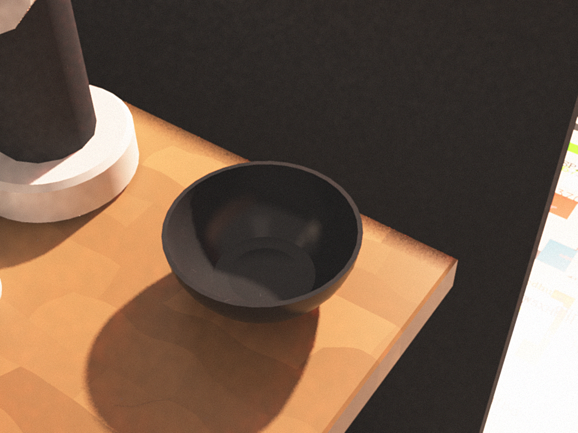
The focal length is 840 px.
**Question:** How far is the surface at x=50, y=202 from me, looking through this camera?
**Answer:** Depth: 0.549 m.

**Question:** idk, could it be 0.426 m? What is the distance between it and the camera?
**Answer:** It's roughly 0.549 m from the lens.

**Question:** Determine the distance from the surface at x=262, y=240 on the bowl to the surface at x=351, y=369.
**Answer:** Around 0.11 m.

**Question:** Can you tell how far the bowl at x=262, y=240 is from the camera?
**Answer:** About 0.547 m.

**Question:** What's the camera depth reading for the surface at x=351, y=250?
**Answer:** The depth is 0.502 m.

